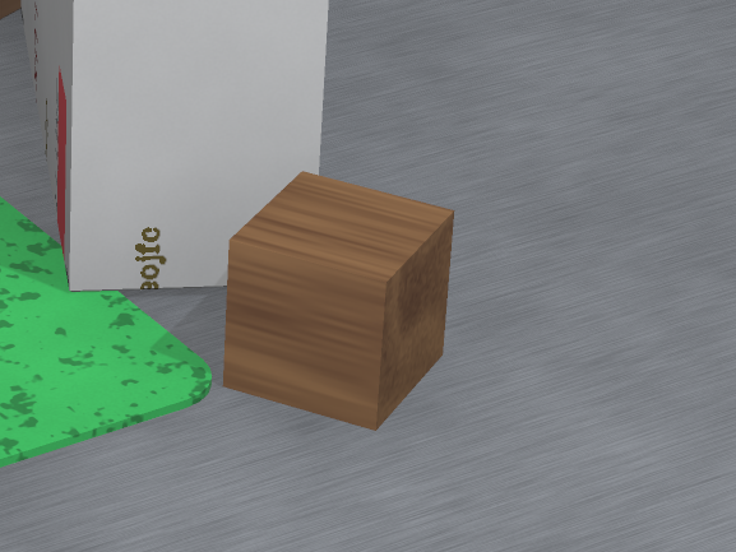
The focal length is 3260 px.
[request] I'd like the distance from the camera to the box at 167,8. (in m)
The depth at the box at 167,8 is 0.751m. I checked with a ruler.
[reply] 0.751m
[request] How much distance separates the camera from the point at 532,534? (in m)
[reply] Approx. 0.709m
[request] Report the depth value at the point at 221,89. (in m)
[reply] Approx. 0.764m
